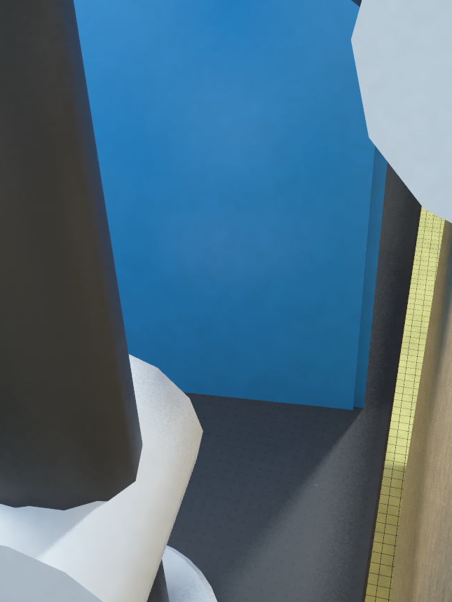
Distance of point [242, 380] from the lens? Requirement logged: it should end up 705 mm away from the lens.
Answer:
618 mm
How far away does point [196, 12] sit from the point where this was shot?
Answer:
439 mm
